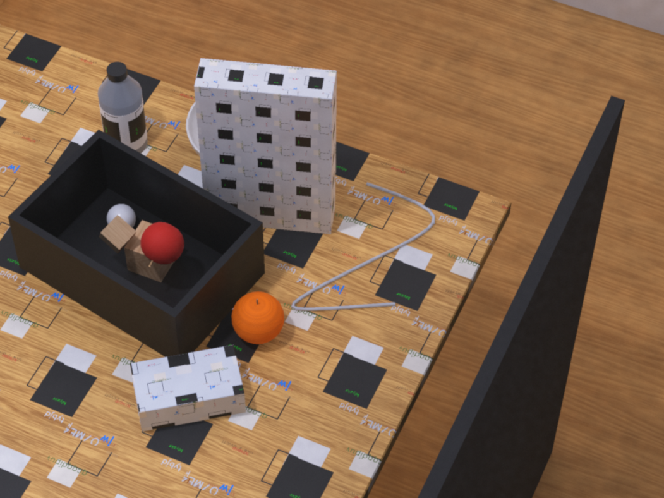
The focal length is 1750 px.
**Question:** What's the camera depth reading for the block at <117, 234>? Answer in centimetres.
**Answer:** Approx. 248 cm

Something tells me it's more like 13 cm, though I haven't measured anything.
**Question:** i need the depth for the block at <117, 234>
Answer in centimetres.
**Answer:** Approx. 248 cm

